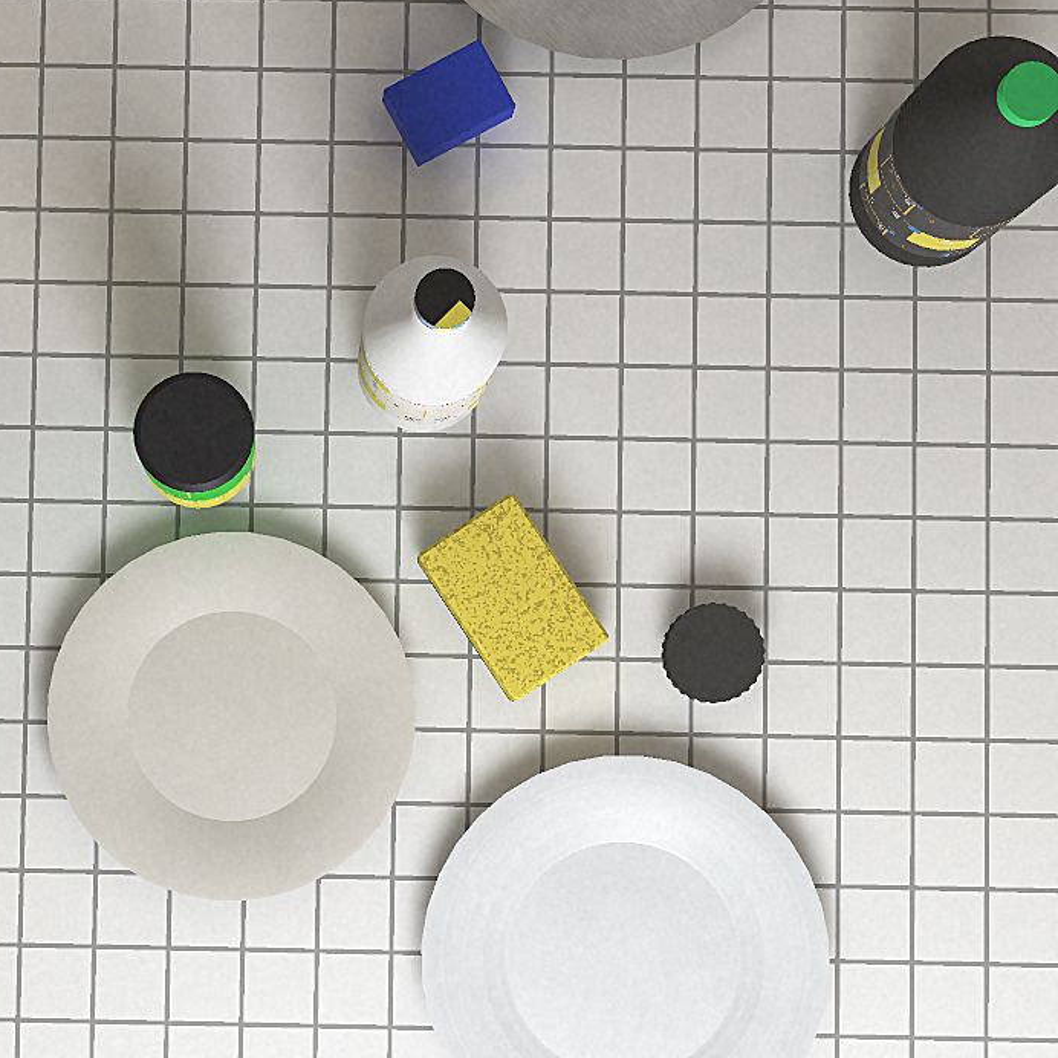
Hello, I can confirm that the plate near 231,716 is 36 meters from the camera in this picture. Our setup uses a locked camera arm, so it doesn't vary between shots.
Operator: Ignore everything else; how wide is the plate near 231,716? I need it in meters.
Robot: 0.21 meters
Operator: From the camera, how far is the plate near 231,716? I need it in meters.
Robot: 36 meters can't be right. It looks like about 2.1 meters.
